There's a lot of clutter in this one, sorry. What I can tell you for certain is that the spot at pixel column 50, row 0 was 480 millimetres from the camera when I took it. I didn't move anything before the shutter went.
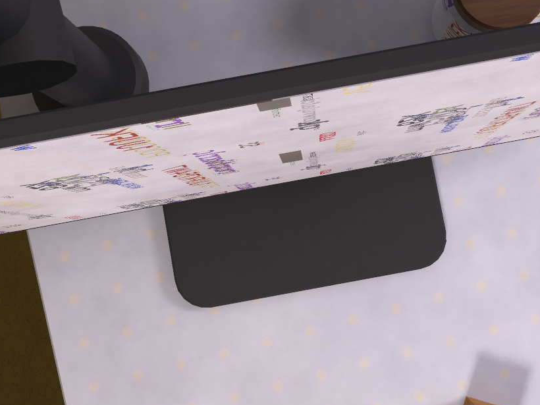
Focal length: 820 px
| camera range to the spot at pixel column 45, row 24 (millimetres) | 471 |
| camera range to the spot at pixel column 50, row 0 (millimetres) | 480 |
